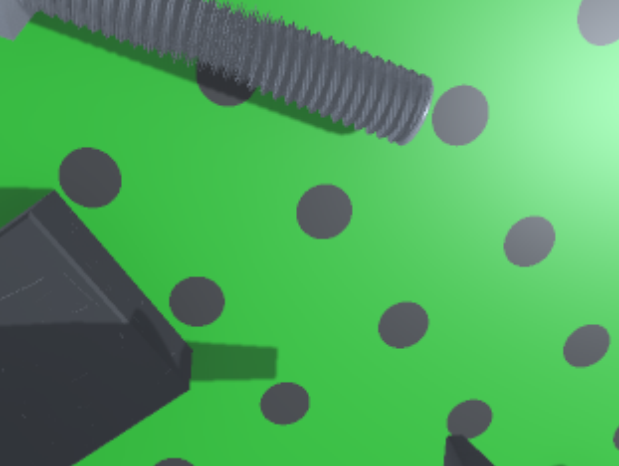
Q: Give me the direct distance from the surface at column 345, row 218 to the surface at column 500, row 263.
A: Measured point to point, the surface at column 345, row 218 and the surface at column 500, row 263 are 45 mm apart.
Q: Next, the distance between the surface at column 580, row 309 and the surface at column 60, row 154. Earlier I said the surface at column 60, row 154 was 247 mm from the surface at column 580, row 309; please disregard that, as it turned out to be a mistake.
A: A string stretched from the surface at column 580, row 309 to the surface at column 60, row 154 would measure 144 mm.
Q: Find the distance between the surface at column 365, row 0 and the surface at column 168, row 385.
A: The direct distance between the surface at column 365, row 0 and the surface at column 168, row 385 works out to 98 mm.
